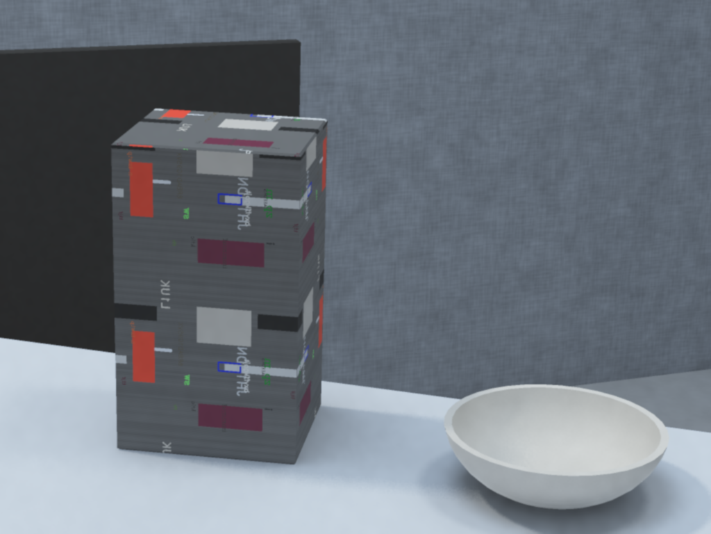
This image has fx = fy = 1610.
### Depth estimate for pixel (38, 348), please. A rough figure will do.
74 cm

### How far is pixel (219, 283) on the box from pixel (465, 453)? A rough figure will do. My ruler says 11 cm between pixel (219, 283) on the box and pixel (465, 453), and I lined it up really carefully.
11 cm

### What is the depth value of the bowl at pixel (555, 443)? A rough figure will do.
63 cm

